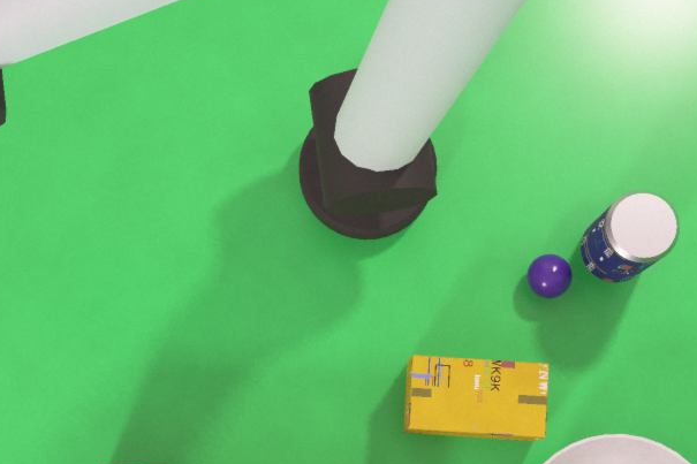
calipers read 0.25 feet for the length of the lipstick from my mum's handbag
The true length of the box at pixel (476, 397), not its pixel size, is 0.4 feet.
